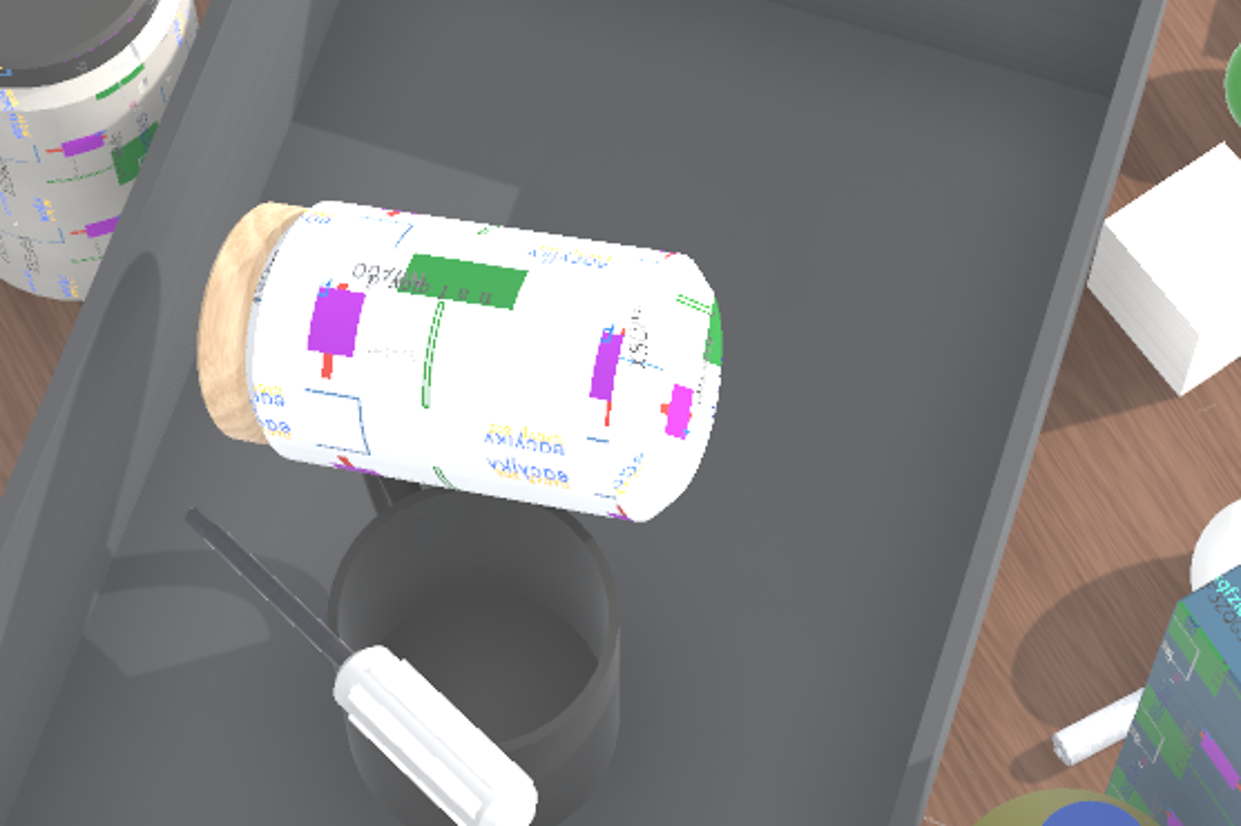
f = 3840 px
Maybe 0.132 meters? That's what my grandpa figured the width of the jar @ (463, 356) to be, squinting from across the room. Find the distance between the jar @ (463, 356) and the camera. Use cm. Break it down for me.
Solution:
Real span: about 7.2 cm
Opposite edges: (437, 486), (480, 223)
Span in the image = sqrt((480 - 437)^2 + (486 - 223)^2) = 266 px
Distance = focal length * real span / span in the image = 3840 * 7.2 / 266 = 103.9 cm
